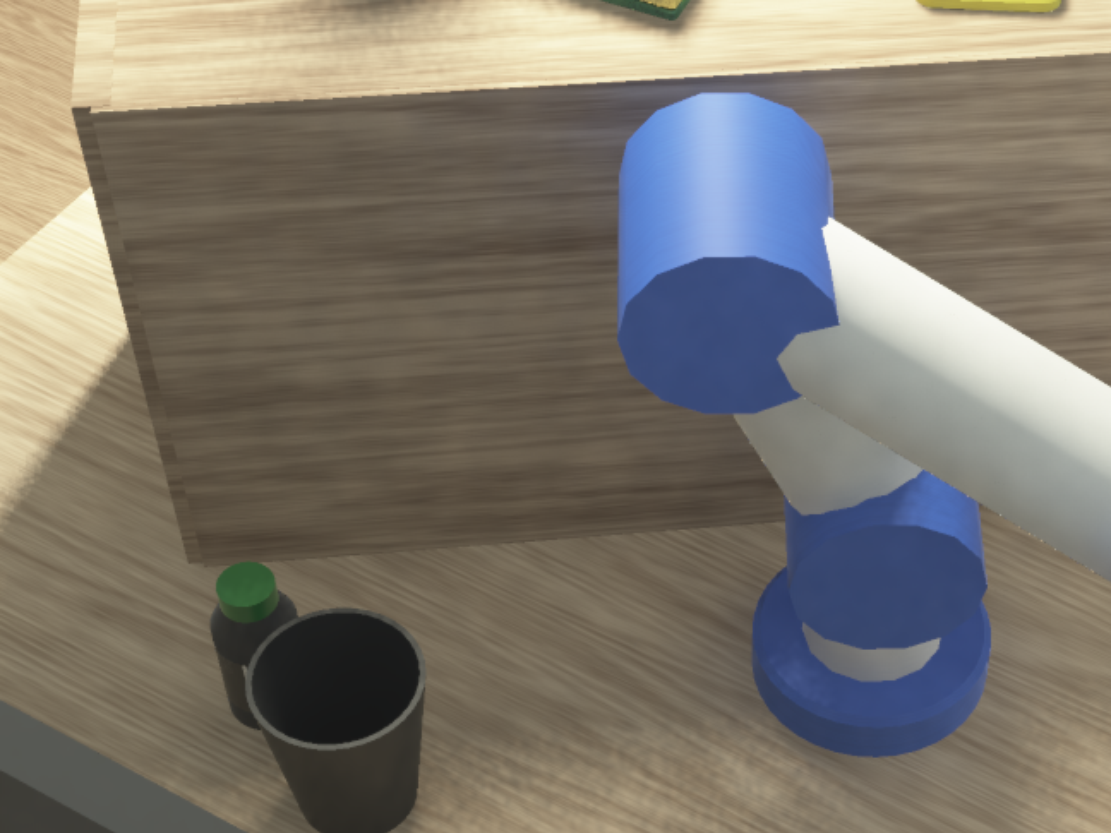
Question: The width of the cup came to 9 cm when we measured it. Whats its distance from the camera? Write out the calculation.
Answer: Real span = 9.0 cm (your figure)
Endpoints: (275, 758), (424, 684)
Apparent span = √((424 − 275)² + (758 − 684)²) = 166 px
Focal length ≈ 2480 px
Distance = focal length × real span ÷ apparent span = 2480 × 9.0 ÷ 166 = 134.5 cm
